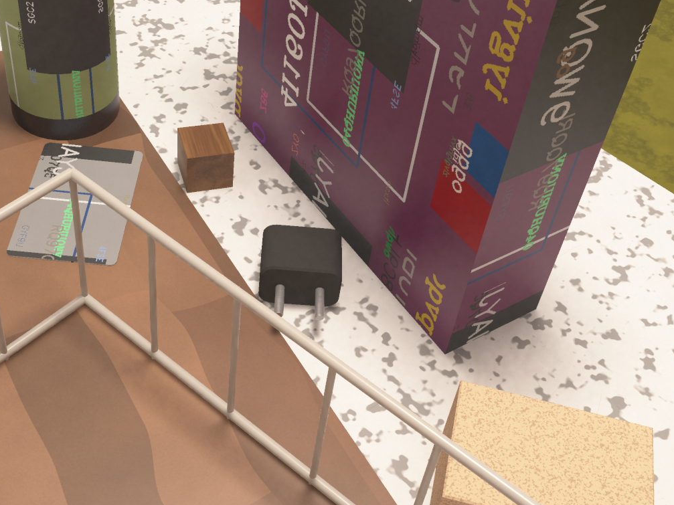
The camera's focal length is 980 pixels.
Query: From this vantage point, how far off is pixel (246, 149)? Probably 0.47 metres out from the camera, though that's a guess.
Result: Roughly 0.552 metres.
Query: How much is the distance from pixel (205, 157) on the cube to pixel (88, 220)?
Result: Roughly 0.068 metres in a straight line.
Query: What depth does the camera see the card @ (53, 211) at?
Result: 0.501 metres from the camera.
